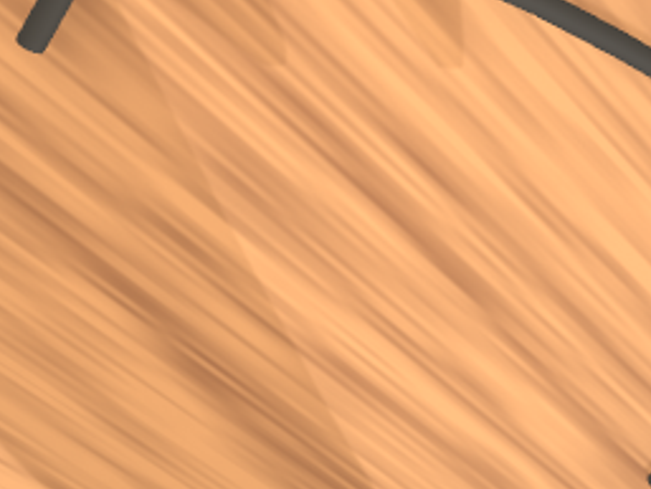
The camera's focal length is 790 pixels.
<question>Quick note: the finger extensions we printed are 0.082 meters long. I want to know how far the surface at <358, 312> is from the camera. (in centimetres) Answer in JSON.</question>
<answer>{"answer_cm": 21.3}</answer>
